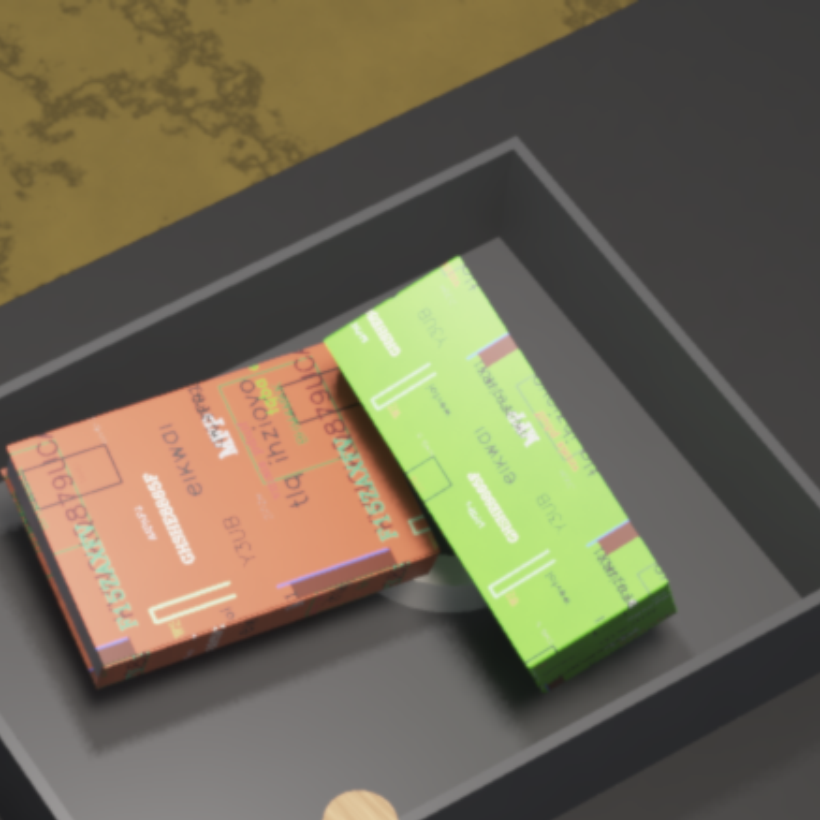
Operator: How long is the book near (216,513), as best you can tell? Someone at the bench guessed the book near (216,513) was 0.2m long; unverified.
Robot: I make the book near (216,513) about 0.18m.
